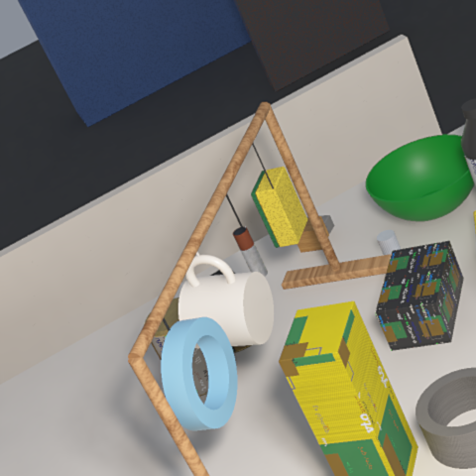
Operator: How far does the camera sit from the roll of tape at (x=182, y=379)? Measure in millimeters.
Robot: 1183 millimetres
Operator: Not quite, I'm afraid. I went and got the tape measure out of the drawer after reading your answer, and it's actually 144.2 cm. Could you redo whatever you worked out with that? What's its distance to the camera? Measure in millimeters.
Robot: 1442 millimetres
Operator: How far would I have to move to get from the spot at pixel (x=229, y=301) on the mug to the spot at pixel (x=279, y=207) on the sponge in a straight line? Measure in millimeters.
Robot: 302 millimetres
